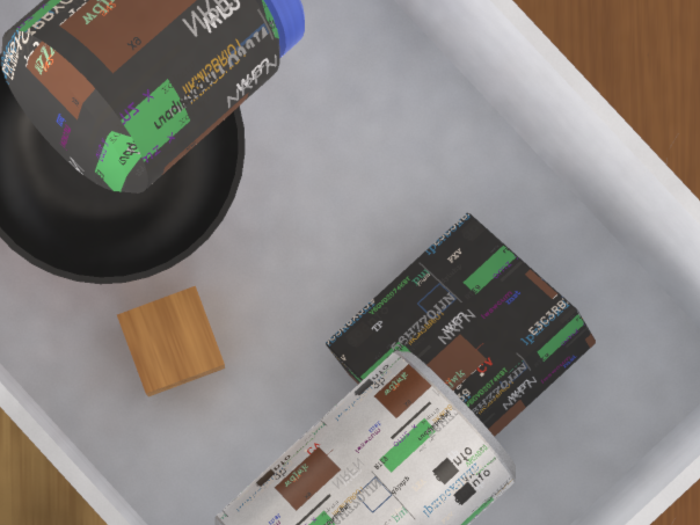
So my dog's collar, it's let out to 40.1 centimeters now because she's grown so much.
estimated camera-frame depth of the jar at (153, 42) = 104.5 centimeters
